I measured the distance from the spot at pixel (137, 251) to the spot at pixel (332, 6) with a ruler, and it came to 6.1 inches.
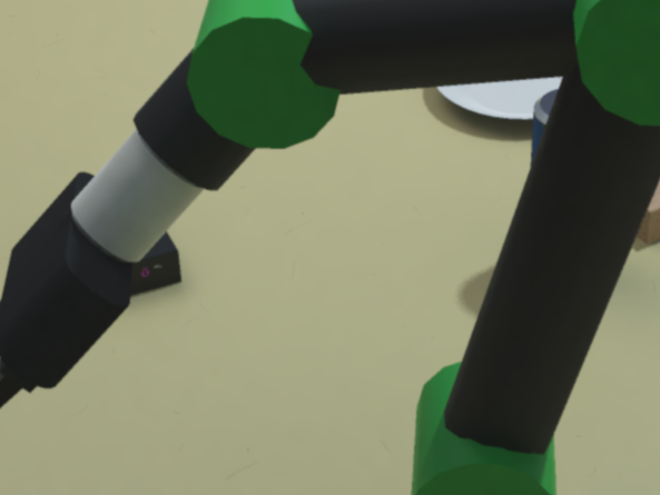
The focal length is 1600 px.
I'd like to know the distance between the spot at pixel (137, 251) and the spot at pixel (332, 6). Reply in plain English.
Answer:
Straight-line distance, the spot at pixel (137, 251) to the spot at pixel (332, 6): 6.1 inches.
